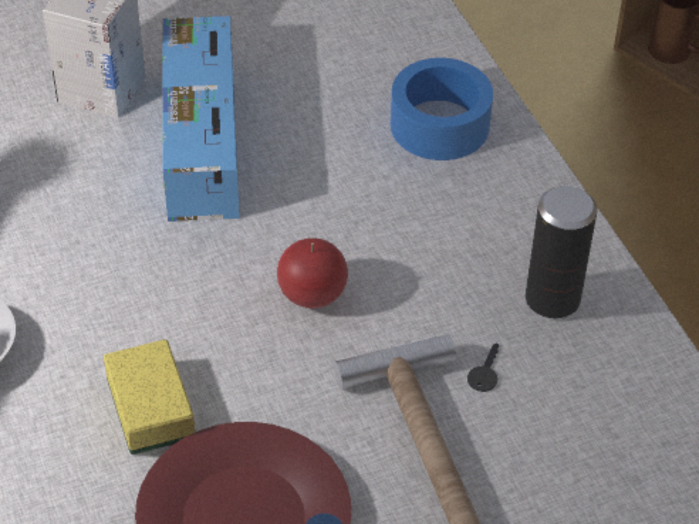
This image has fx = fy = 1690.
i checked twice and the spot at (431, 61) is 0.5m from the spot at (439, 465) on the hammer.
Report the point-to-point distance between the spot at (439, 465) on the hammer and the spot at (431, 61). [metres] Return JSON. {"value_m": 0.5}
